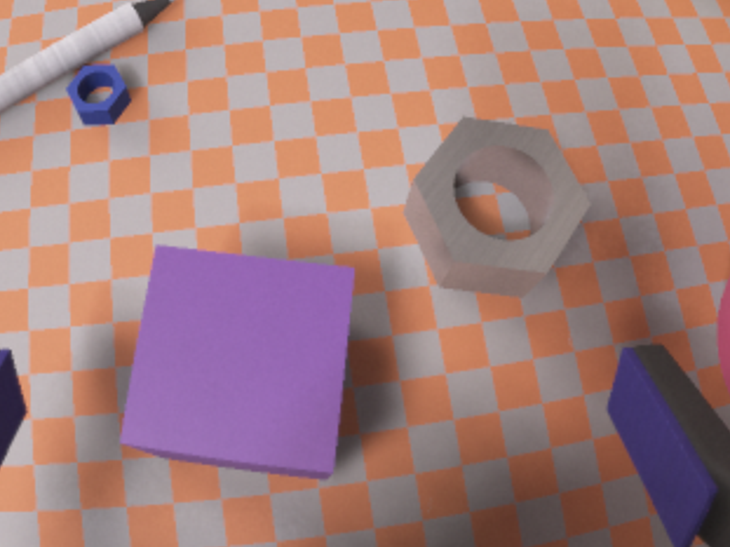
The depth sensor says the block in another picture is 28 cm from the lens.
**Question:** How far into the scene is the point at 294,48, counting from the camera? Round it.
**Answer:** 17 cm

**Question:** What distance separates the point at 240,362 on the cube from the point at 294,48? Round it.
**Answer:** 9 cm

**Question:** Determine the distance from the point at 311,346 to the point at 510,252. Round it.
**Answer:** 5 cm

